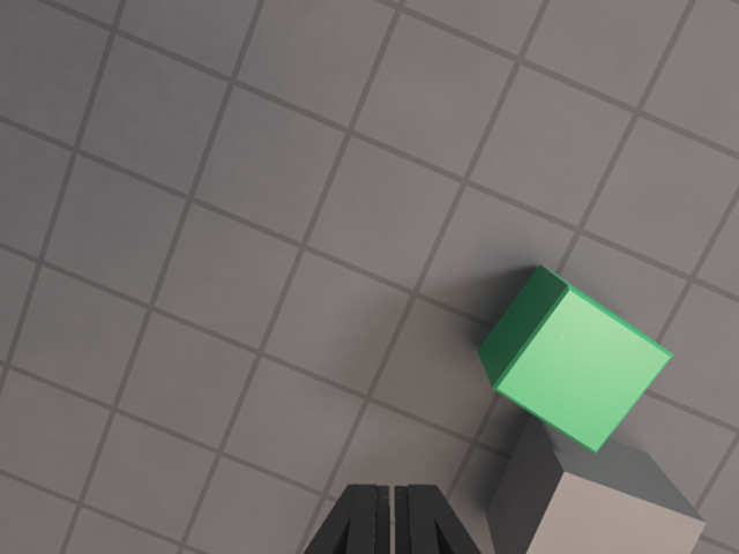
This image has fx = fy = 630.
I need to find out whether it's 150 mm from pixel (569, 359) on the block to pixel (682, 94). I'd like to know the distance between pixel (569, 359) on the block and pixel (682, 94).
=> Somewhere around 106 mm.
